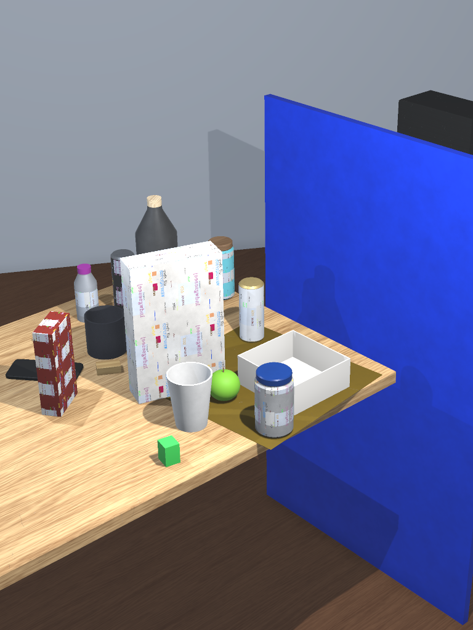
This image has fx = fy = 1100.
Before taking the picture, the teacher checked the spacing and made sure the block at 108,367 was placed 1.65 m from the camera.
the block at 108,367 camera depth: 1.65 m
